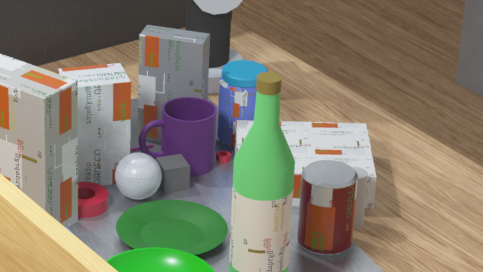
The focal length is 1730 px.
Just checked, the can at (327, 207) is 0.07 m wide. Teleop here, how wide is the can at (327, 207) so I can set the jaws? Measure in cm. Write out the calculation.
Real span = 7.0 cm (your figure)
No estimate is needed, so the answer is 7.0 cm.
